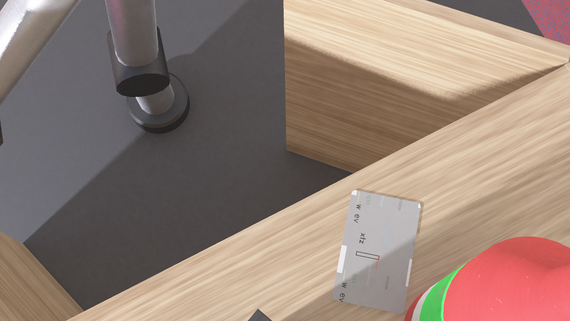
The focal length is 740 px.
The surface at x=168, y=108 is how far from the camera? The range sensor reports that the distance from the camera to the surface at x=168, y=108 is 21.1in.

21.1in

